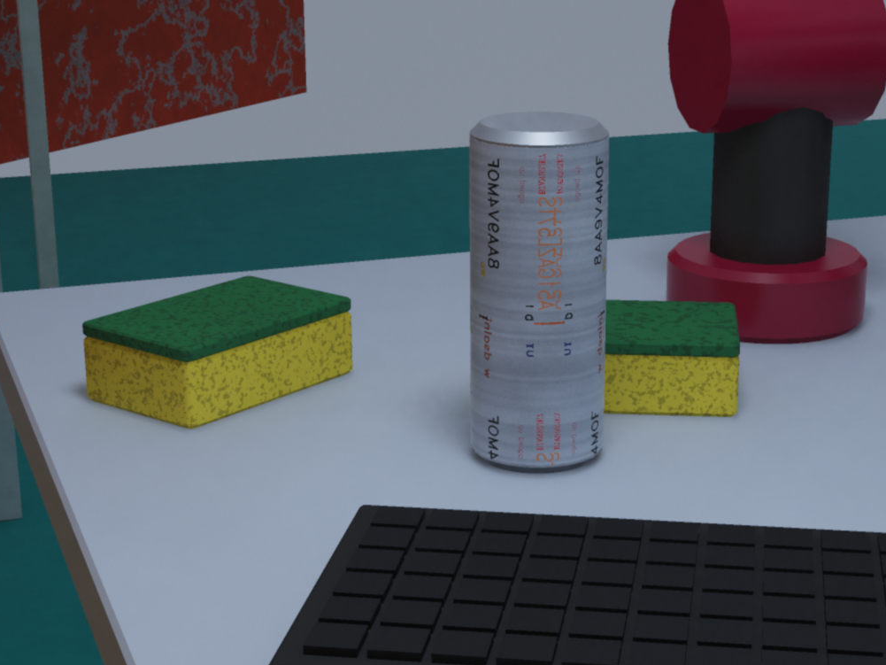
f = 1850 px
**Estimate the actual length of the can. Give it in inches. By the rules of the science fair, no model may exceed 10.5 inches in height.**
Somewhere around 5.5 inches.

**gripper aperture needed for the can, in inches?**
Something like 2 inches.

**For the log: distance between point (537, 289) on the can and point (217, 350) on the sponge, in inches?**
Looks like 6 inches.

